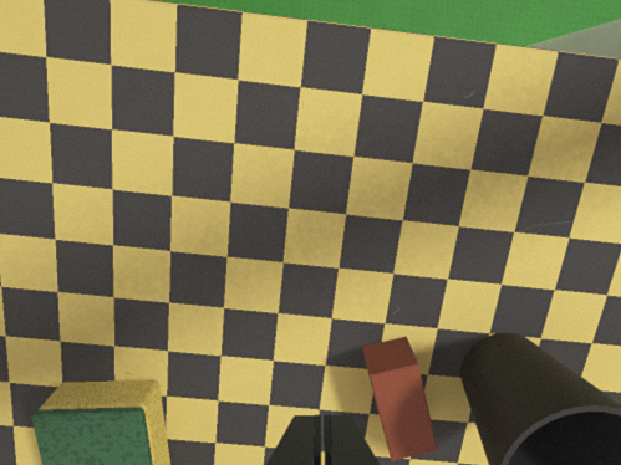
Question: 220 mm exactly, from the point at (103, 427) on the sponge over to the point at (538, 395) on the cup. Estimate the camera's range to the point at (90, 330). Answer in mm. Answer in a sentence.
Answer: The camera is 256 mm from the point at (90, 330).

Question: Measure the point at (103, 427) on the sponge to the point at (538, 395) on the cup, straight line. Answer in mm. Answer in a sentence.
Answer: It comes to 220 mm.

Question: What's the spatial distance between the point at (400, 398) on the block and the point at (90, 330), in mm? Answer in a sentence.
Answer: I get 181 mm.

